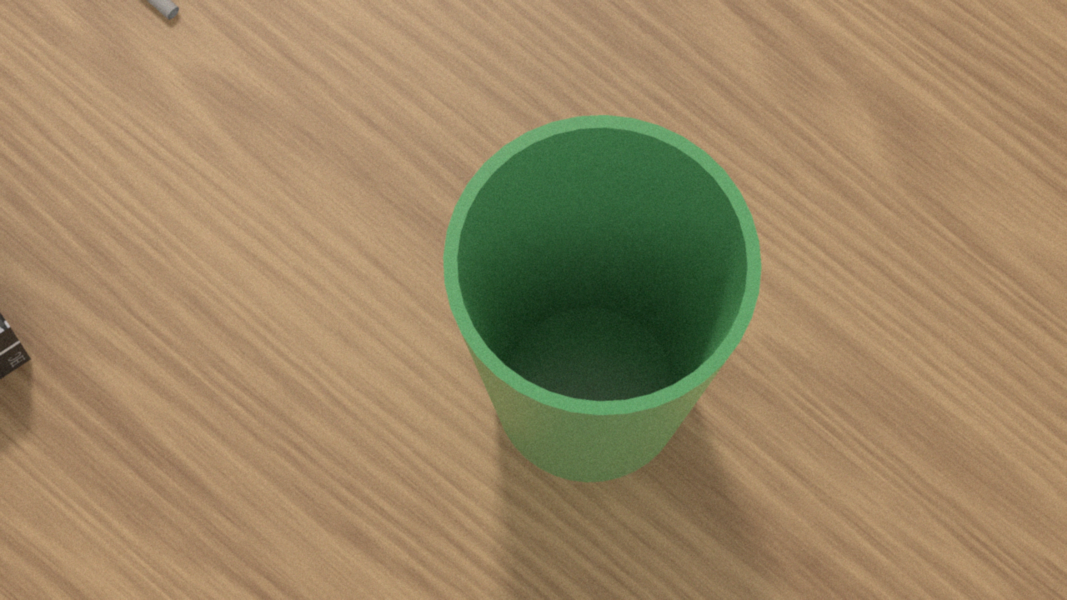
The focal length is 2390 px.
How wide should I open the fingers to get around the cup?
~6.7 centimeters
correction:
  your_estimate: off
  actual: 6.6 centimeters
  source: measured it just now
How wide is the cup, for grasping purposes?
6.6 centimeters
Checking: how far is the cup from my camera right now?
~58.4 centimeters
